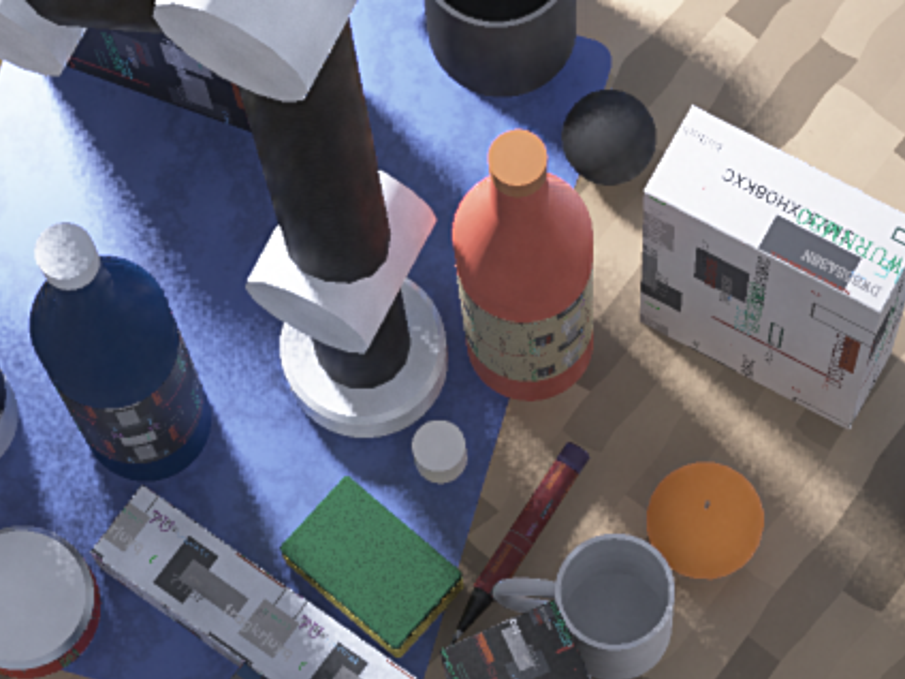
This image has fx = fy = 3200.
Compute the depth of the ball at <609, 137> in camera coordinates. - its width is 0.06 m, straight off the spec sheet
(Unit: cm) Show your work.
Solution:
True size ≈ 6.0 cm, as given
Edges: (562, 137), (656, 137)
Apparent size = 656 − 562 = 94 px
Depth = focal length × true size / apparent size = 3200 × 6.0 / 94 = 204.3 cm
